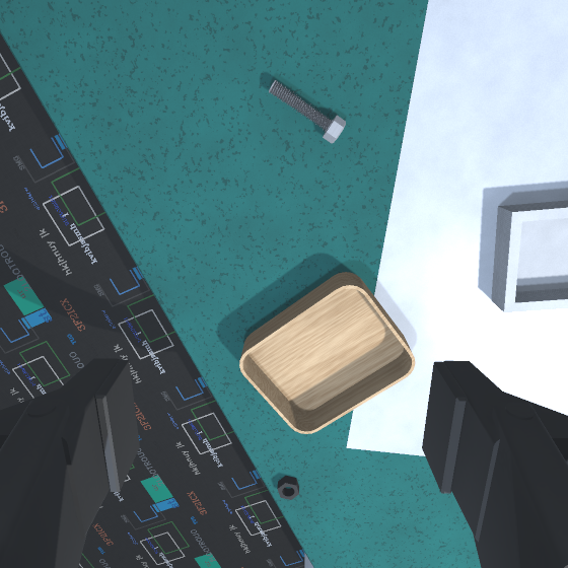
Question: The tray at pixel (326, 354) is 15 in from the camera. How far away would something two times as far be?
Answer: That would be 30 in.

